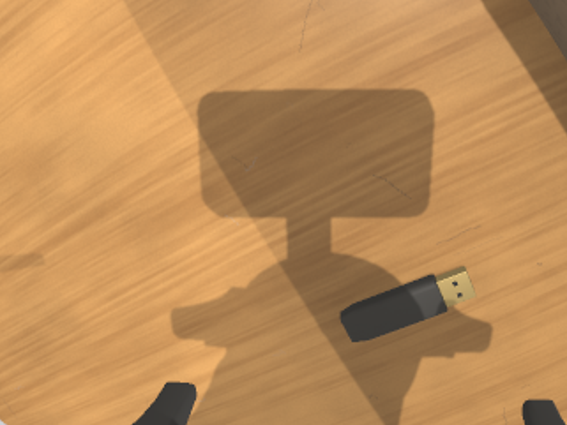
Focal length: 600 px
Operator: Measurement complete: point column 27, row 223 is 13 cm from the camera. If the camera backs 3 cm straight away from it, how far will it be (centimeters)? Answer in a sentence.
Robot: It works out to 16 cm.
